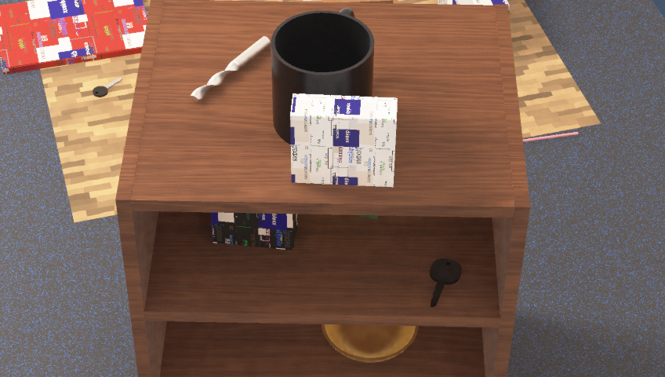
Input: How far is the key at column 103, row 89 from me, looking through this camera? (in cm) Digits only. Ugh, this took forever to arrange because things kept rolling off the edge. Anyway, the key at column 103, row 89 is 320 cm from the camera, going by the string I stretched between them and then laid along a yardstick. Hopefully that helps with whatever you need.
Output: 320
